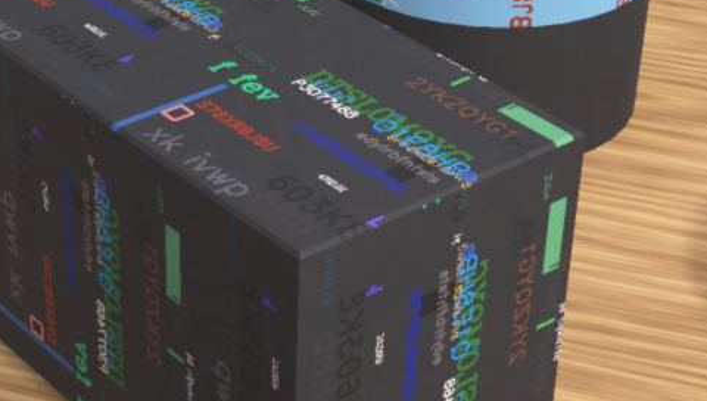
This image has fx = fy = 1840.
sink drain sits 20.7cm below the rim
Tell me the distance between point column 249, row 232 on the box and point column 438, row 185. About 3.4cm.
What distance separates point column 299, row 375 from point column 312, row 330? Close to 0.8cm.
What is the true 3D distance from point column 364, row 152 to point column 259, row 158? Somewhere around 1.9cm.
